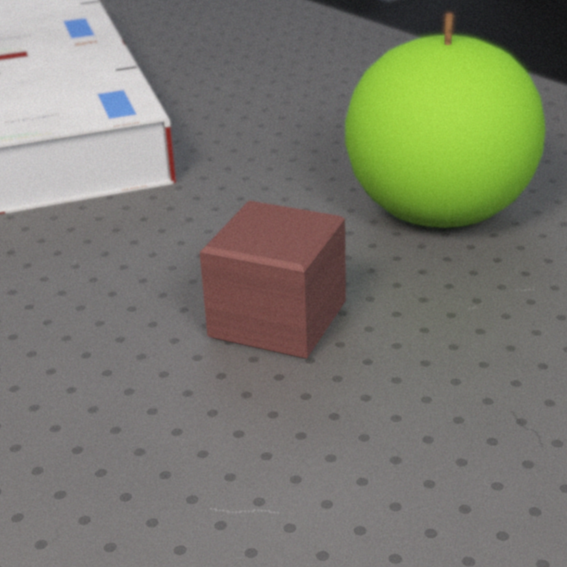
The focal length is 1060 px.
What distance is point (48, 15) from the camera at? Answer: ~507 mm
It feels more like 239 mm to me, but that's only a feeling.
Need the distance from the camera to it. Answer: ~507 mm
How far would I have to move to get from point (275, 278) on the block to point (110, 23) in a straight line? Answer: ~243 mm
